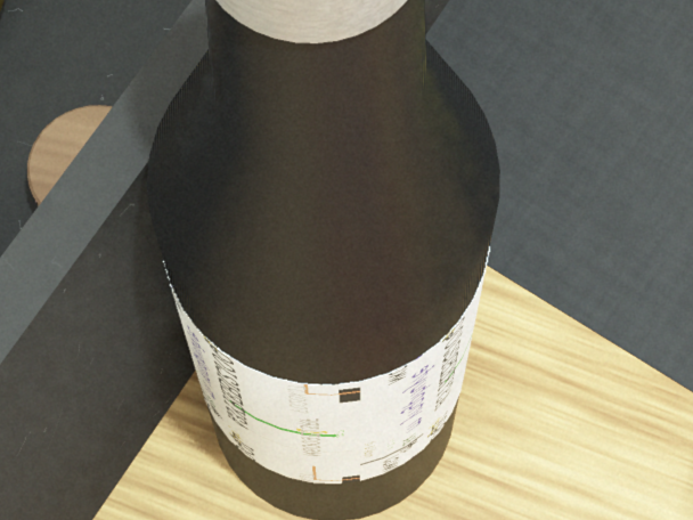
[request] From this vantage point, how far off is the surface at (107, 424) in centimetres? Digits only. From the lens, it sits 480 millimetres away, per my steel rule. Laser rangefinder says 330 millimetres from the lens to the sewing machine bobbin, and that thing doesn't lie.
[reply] 48
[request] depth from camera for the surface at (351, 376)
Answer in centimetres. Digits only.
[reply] 37.9
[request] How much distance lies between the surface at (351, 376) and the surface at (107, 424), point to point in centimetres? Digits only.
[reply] 12.4
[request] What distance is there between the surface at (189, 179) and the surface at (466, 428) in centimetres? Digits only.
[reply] 21.4
